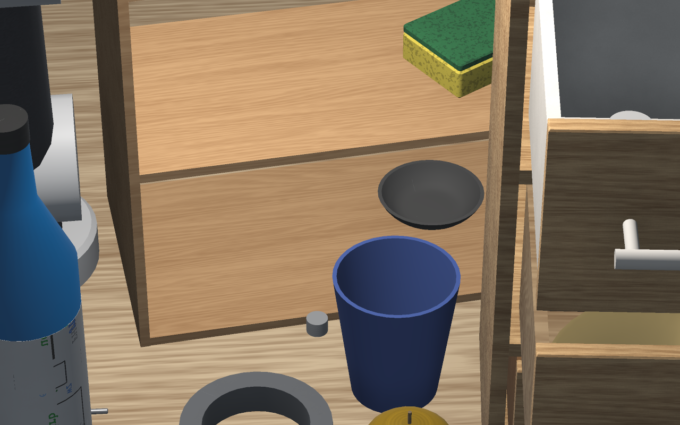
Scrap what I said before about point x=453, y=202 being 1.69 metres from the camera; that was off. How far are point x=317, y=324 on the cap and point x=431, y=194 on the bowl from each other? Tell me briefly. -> I'd say 0.18 metres.
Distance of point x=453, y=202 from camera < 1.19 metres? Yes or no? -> no
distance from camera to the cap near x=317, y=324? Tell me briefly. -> Estimated at 1.78 metres.
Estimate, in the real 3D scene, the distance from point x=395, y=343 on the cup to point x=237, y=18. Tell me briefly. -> About 0.31 metres apart.
